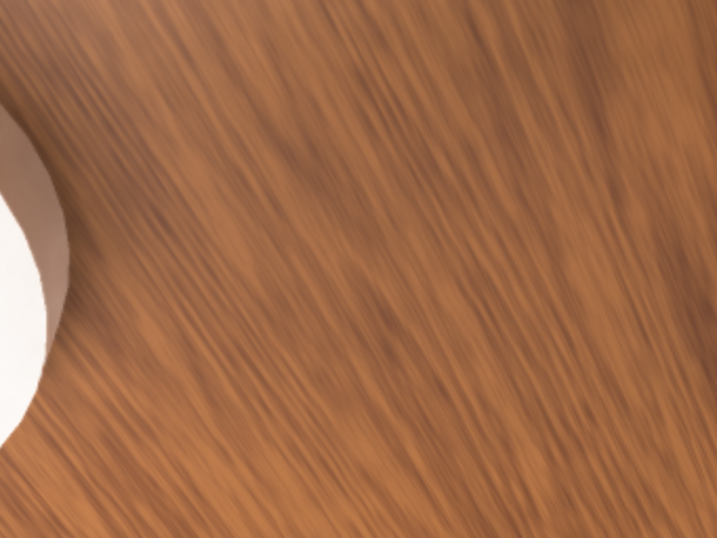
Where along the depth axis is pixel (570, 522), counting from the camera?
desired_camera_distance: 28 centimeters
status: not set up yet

25.3 centimeters.

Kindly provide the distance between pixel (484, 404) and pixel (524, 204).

4.8 centimeters.

